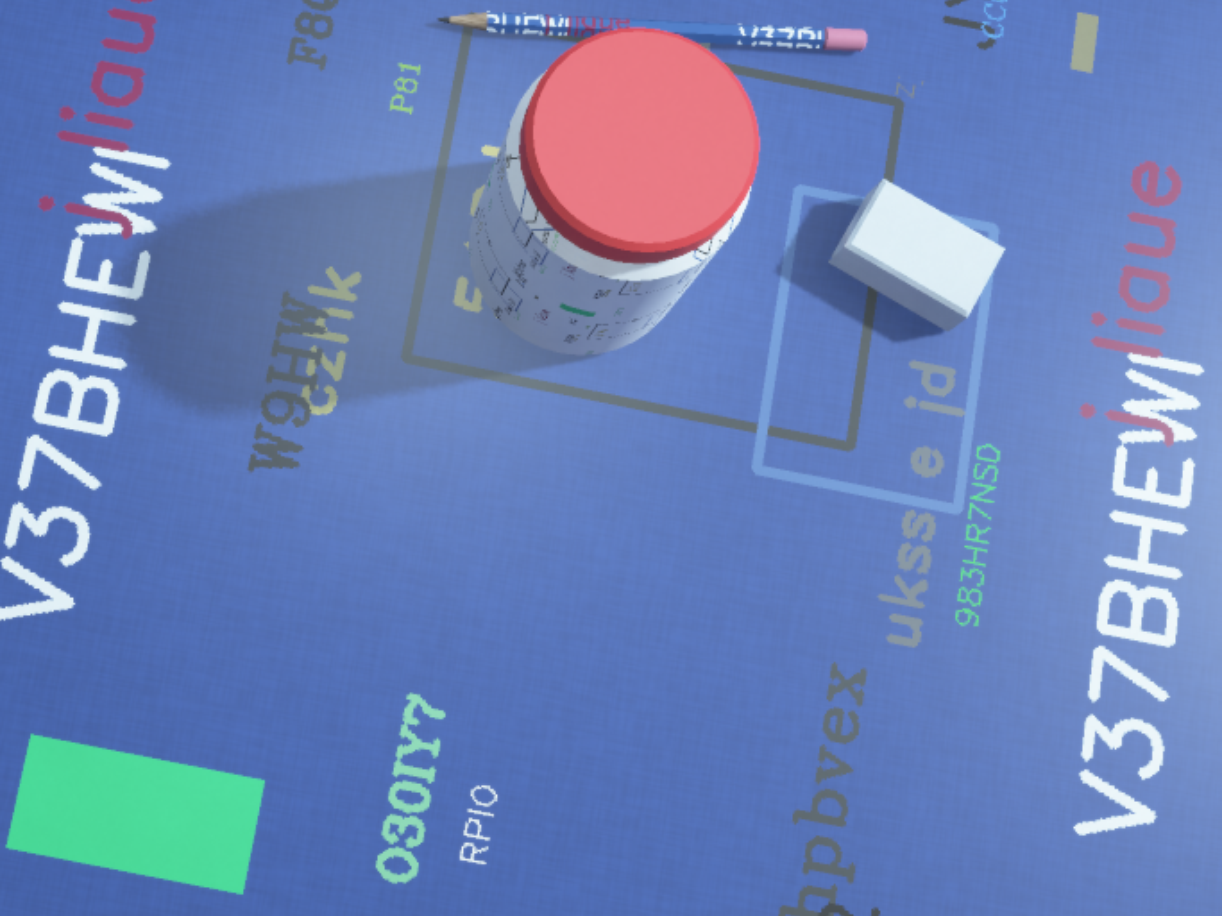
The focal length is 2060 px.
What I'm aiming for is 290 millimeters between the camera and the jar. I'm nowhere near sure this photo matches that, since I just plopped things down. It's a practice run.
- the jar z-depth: 568 millimeters
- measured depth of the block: 665 millimeters
